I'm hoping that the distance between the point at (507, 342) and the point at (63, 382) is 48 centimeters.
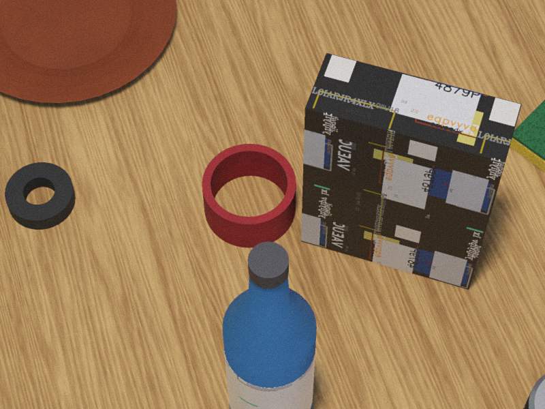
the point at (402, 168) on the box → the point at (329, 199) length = 11 centimeters.
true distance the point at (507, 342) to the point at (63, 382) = 42 centimeters.
